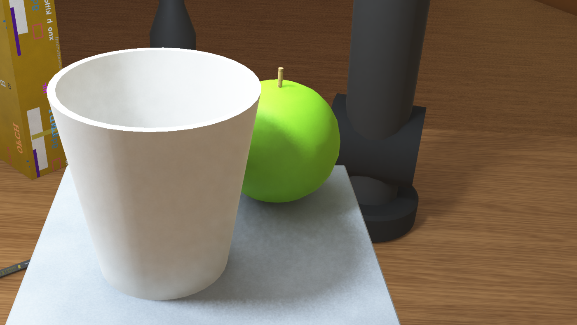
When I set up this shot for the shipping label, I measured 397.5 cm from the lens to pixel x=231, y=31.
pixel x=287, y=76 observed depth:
338.3 cm
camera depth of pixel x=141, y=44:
367 cm
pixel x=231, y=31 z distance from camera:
397.5 cm
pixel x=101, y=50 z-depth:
355.2 cm
